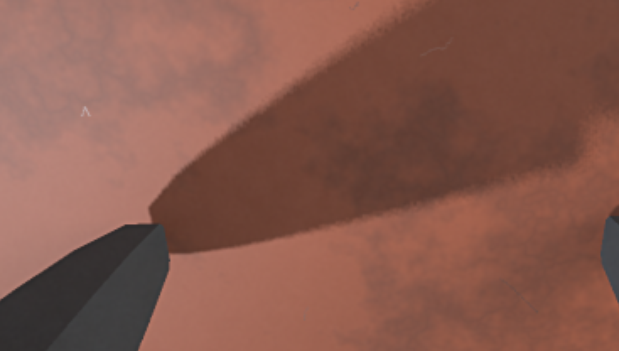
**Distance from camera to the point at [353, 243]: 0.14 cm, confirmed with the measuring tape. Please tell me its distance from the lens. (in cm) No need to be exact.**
About 14 cm, going by the photo. Is 0.14 cm a typo?

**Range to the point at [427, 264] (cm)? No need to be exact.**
14 cm.

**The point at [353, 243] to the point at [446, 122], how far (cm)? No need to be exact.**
3 cm.

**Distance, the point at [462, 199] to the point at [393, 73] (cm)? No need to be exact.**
3 cm.

